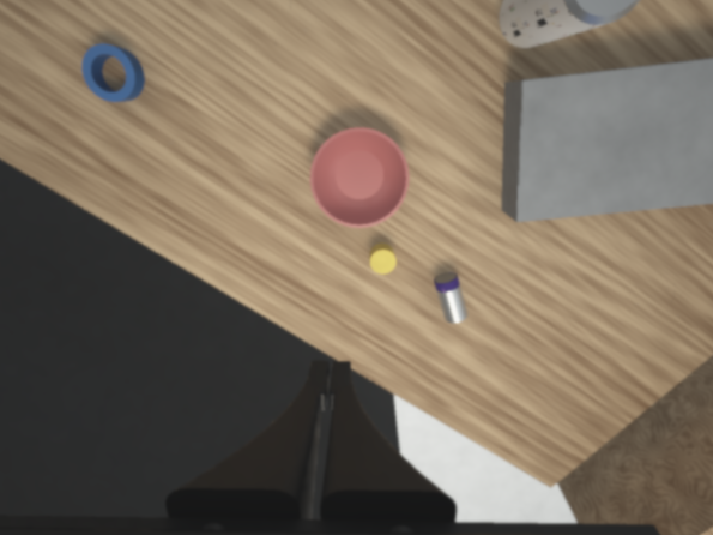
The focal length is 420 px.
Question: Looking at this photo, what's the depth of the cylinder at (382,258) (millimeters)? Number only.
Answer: 441

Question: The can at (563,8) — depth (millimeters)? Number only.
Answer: 269

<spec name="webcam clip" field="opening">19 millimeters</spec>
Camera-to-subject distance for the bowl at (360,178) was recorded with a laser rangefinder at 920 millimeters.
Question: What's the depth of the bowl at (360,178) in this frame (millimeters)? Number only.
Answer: 920

